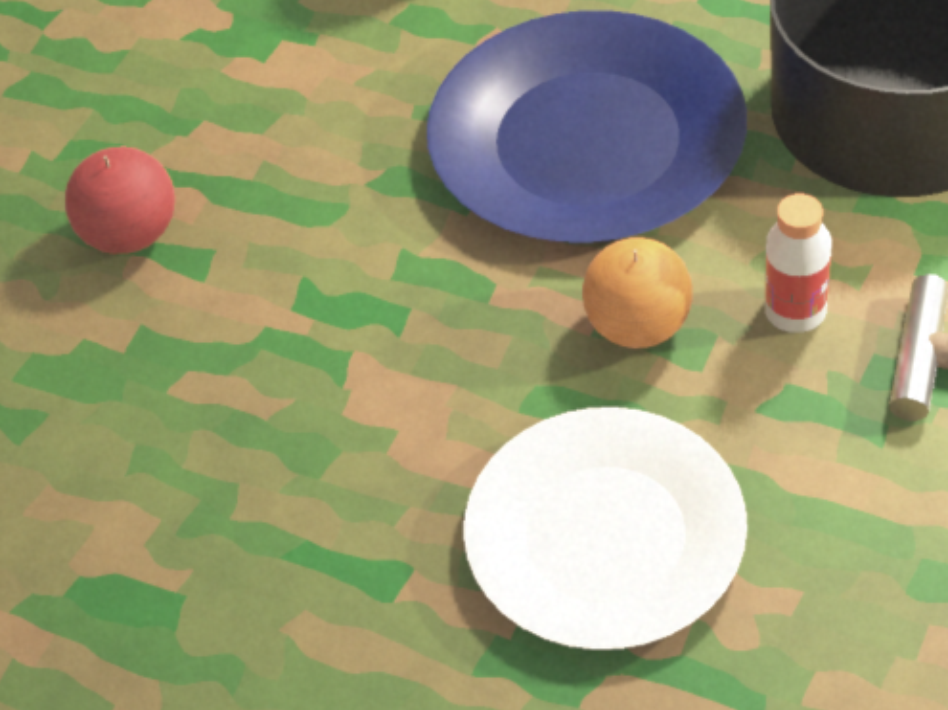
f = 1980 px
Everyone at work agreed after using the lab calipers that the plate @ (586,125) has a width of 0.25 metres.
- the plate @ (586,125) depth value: 1.58 metres
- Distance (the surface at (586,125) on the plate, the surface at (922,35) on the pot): 0.29 metres
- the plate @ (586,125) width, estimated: 0.25 metres
